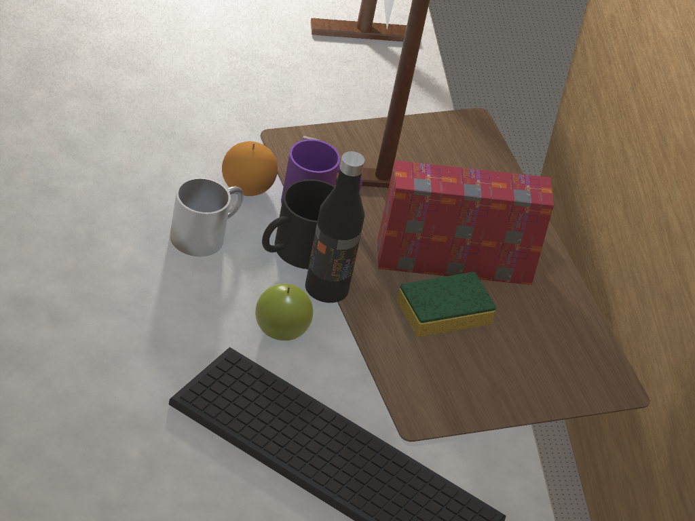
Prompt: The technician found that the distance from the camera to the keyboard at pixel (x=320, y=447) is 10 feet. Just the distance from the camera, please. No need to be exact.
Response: 10 feet

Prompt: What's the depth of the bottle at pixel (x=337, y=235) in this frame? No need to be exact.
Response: 10 feet

